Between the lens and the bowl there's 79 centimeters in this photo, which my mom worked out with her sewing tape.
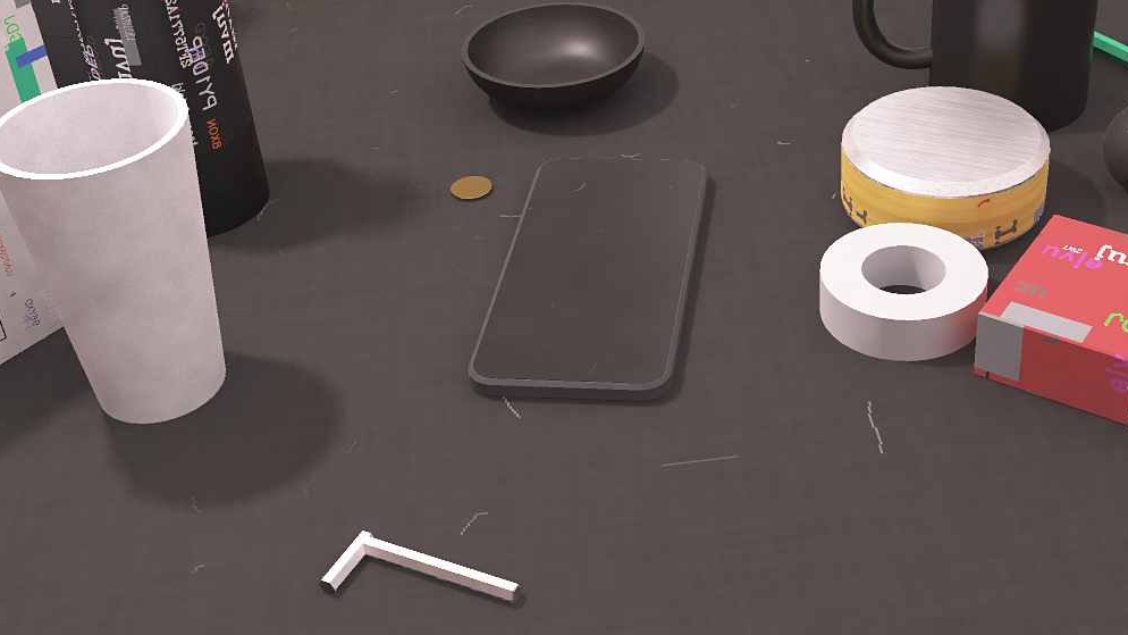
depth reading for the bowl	79 centimeters
